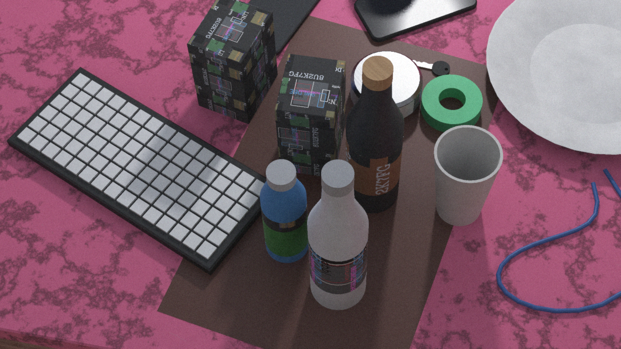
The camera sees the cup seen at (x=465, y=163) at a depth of 118.5 cm.
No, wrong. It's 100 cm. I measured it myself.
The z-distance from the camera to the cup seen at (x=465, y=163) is 100 cm.
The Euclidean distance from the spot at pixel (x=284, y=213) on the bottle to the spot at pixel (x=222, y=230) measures 10.5 cm.
